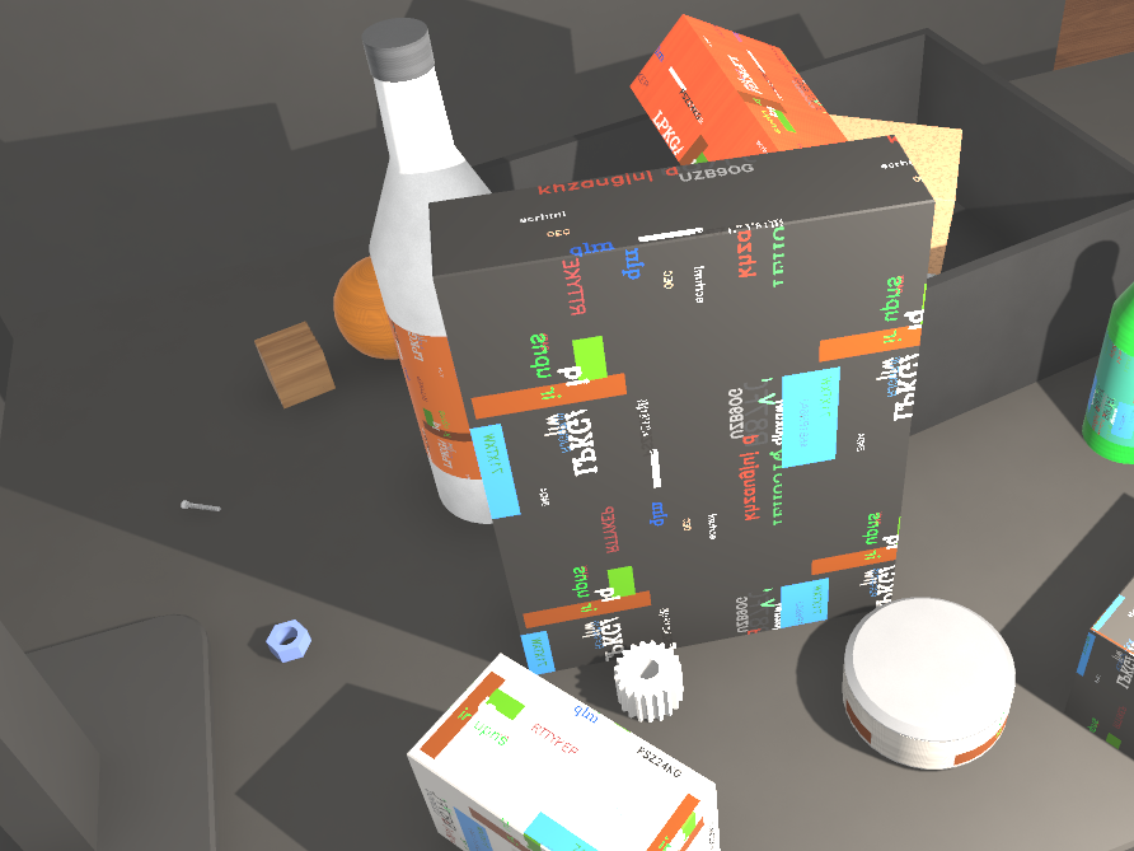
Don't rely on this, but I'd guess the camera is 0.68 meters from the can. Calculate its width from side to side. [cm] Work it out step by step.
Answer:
Distance ≈ 59.0 cm
Edge pixels: (845, 662), (1010, 703)
Size in pixels = √((1010 - 845)² + (703 - 662)²) = 170 px
Focal length ≈ 1190 px
Physical size = distance · size in pixels / focal length = 59.0 · 170 / 1190 = 8.4 cm
